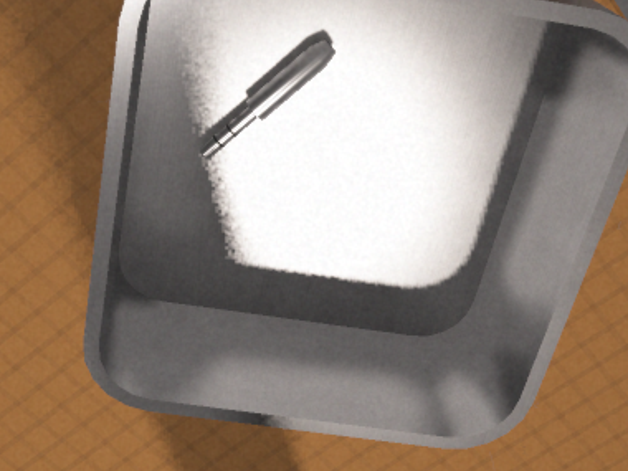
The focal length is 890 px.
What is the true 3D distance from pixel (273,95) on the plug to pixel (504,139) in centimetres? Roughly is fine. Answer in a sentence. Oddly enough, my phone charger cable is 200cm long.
The distance from pixel (273,95) on the plug to pixel (504,139) is 11cm.
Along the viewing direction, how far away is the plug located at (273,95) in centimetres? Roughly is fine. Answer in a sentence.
In camera coordinates, the plug located at (273,95) has a depth of 37cm.
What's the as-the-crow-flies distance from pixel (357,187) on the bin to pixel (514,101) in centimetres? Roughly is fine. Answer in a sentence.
Going straight from pixel (357,187) on the bin to pixel (514,101) covers 8cm.
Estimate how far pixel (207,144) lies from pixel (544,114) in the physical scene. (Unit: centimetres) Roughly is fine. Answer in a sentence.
The vector from pixel (544,114) to pixel (207,144) has a length of 14cm.
